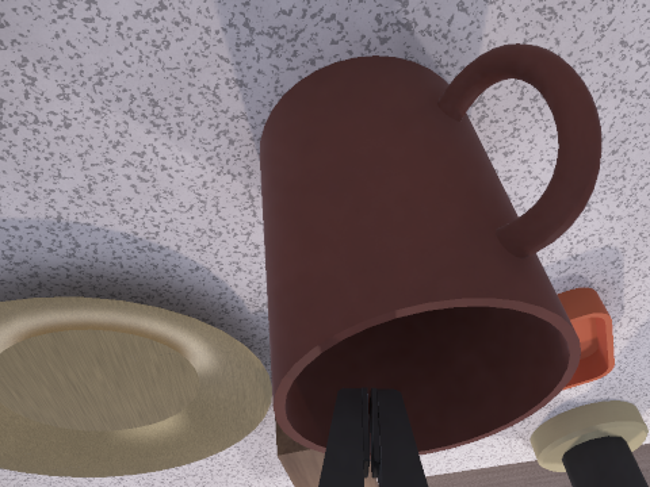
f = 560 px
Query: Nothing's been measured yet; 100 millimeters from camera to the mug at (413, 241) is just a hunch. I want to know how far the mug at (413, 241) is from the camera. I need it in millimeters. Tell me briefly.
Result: Roughly 134 millimeters from the viewpoint.
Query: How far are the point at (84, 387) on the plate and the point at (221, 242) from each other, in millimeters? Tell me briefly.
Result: 135 millimeters
